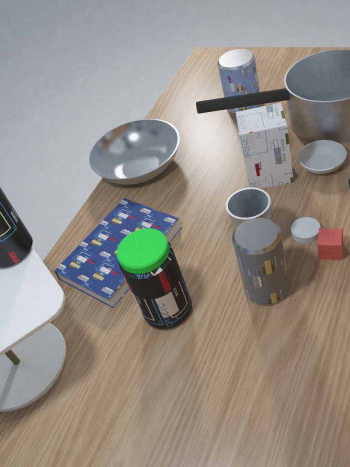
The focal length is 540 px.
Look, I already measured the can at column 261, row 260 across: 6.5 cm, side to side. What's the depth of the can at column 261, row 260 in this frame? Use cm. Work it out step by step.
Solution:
Real size = 6.5 cm (as stated)
Opposite edges: (238, 265), (284, 256)
Size in the image = sqrt((284 - 238)**2 + (265 - 256)**2) = 47 px
Distance = focal length * real size / size in the image = 540 * 6.5 / 47 = 74.7 cm
